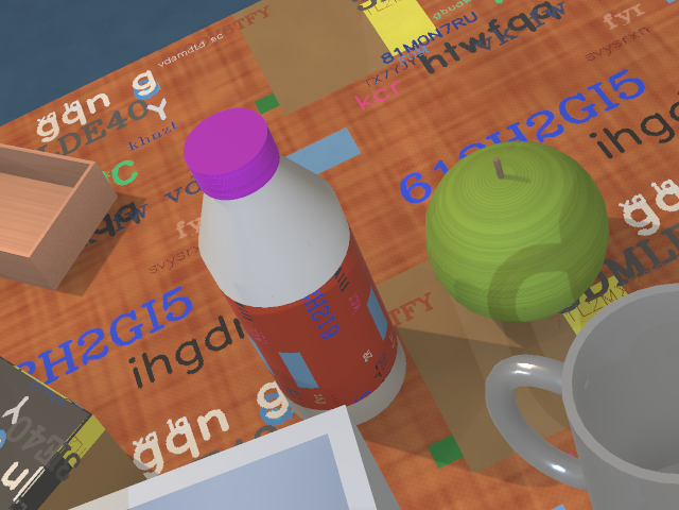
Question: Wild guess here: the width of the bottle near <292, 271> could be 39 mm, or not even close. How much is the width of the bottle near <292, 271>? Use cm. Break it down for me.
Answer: Distance from the camera ≈ 44.8 cm
Edges: (226, 299), (353, 235)
Span in the image = √((353 − 226)² + (299 − 235)²) = 142 px
Focal length ≈ 1230 px
Actual span = distance from the camera × span in the image ÷ focal length = 44.8 × 142 ÷ 1230 = 5.2 cm
